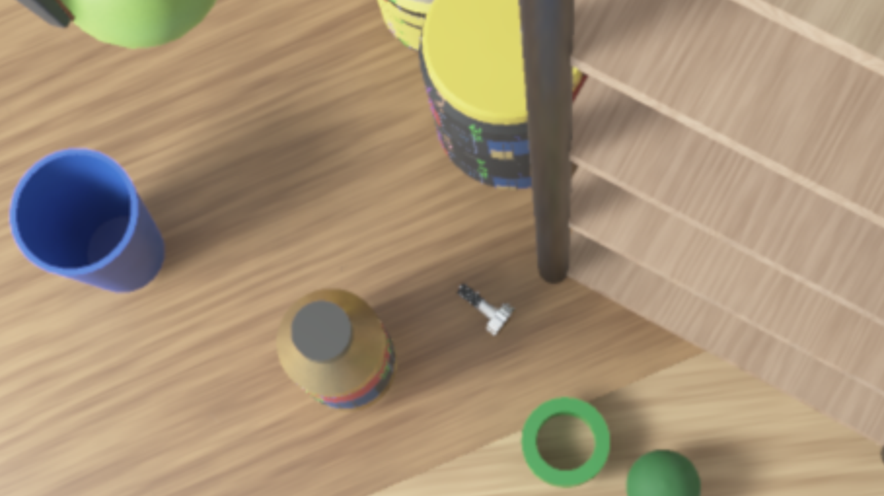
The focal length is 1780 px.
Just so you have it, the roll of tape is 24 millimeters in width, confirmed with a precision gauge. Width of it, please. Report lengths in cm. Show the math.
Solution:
Physical size = 2.4 cm (given)
No estimate is needed, so the answer is 2.4 cm.
